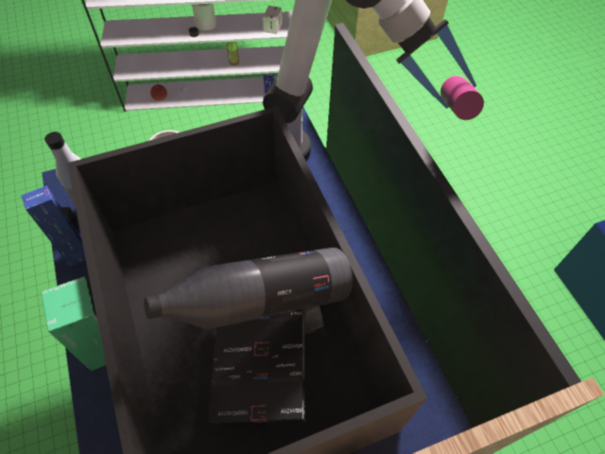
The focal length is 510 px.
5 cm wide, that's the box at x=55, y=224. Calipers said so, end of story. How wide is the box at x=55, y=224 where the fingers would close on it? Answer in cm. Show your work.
True span = 5.0 cm (as stated)
There's nothing to calculate: the width is 5.0 cm.
